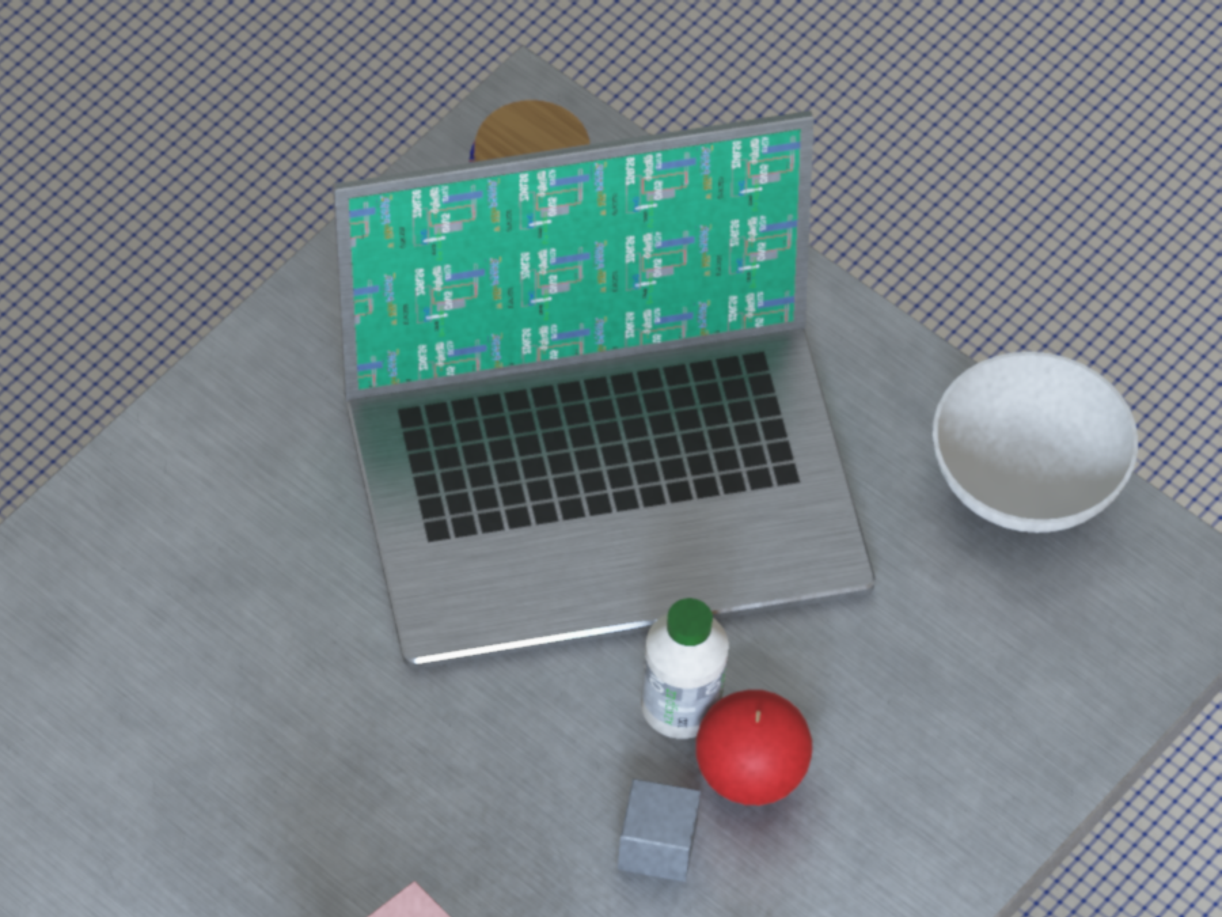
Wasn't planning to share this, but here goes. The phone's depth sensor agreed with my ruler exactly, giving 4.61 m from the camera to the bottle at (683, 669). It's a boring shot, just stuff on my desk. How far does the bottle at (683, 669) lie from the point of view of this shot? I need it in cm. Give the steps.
Distance from the camera ≈ 461.0 cm (from the question)
So the depth is 461.0 cm.
